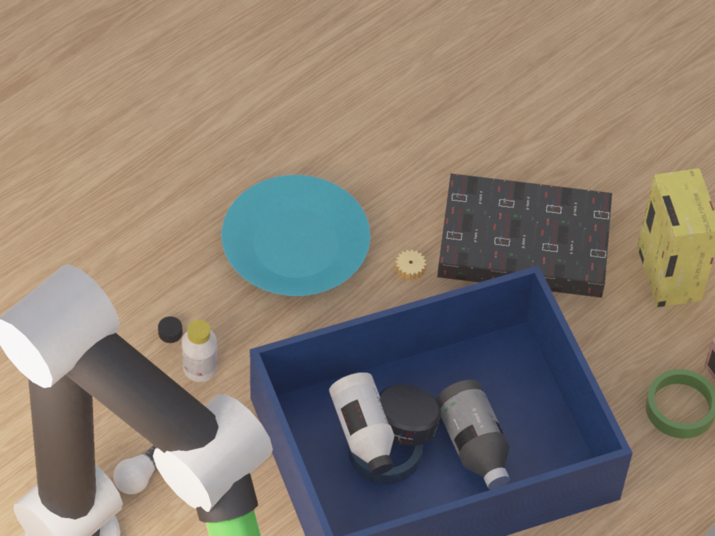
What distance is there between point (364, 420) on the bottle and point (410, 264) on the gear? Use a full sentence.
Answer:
The Euclidean distance from point (364, 420) on the bottle to point (410, 264) on the gear measures 1.1 feet.
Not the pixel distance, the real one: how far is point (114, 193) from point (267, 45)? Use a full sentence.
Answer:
A string stretched from point (114, 193) to point (267, 45) would measure 1.1 feet.
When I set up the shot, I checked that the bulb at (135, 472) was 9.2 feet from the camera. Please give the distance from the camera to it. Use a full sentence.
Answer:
The z-distance from the camera to the bulb at (135, 472) is 9.2 feet.
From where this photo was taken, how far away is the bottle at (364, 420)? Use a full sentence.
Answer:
In camera coordinates, the bottle at (364, 420) has a depth of 9.1 feet.
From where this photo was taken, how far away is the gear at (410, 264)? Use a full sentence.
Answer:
The range from the camera to the gear at (410, 264) is 10 feet.
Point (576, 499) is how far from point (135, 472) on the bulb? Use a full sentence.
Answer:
The segment joining point (135, 472) on the bulb and point (576, 499) has a length of 1.8 feet.
